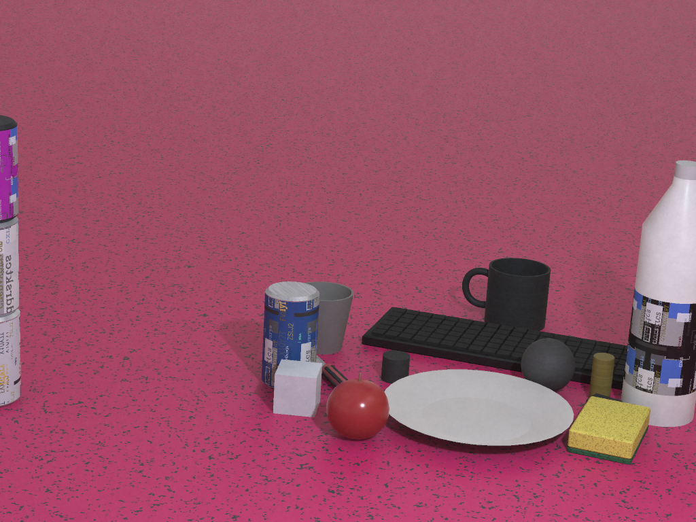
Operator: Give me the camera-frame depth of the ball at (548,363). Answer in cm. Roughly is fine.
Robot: 177
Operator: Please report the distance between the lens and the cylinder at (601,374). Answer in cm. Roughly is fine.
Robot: 177
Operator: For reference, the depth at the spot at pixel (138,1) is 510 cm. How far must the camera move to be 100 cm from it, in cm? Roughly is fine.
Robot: 410
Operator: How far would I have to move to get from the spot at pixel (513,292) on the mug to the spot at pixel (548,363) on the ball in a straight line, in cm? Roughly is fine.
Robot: 24
